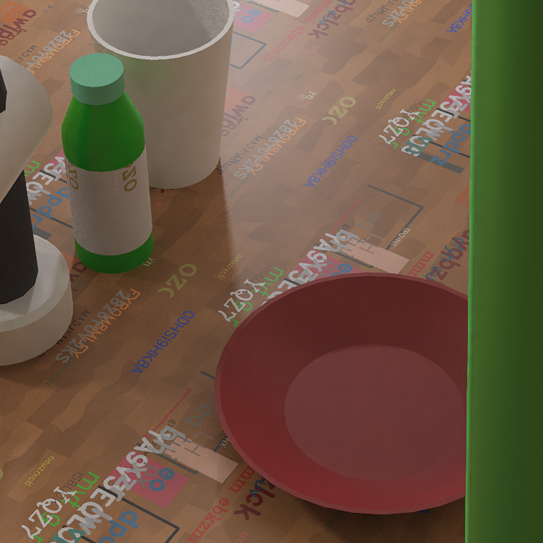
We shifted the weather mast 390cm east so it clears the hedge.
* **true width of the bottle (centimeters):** 4.6
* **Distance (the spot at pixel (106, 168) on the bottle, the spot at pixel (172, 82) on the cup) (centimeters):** 7.3
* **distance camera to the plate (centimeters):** 101.4
